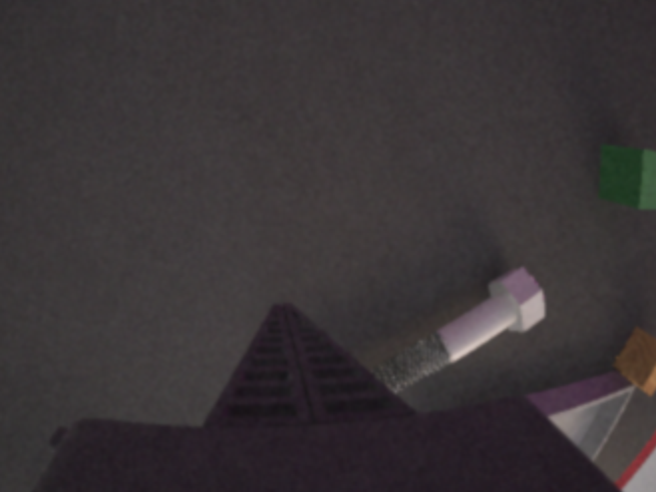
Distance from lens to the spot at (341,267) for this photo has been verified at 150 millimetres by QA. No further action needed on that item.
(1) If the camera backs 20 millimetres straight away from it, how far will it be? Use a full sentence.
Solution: That comes to 170 millimetres.
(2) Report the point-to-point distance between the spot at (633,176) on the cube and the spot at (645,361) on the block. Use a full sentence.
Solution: A string stretched from the spot at (633,176) on the cube to the spot at (645,361) on the block would measure 153 millimetres.
